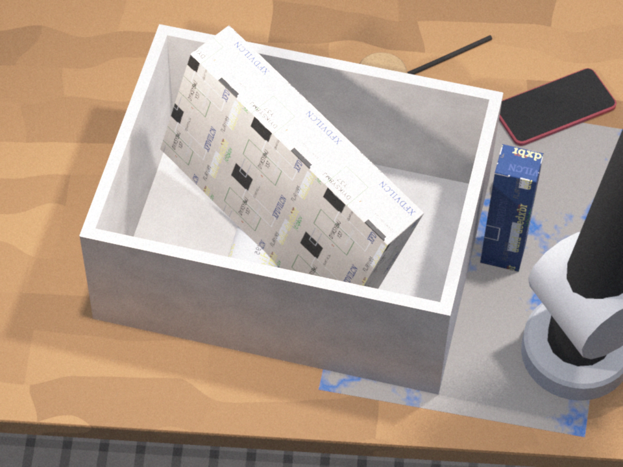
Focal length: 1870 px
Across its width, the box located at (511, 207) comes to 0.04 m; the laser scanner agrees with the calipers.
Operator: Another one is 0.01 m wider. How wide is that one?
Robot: Going by the figure you gave, it's 0.05 m.
